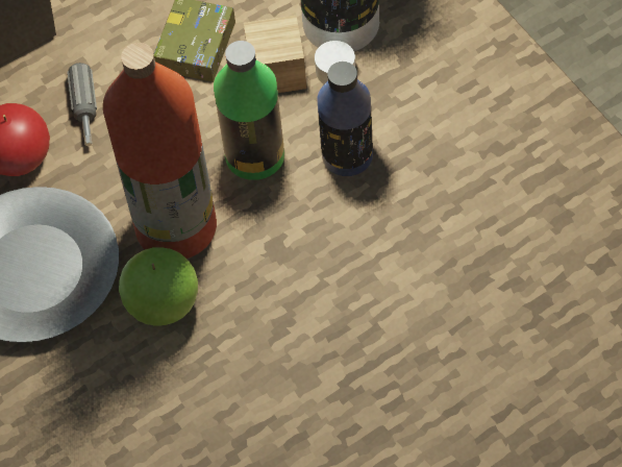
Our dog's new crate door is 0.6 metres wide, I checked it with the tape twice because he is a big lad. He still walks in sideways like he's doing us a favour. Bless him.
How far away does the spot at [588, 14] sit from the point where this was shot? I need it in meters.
I'd say 2.98 metres.
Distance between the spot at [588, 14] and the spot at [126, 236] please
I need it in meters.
It's about 1.27 metres.
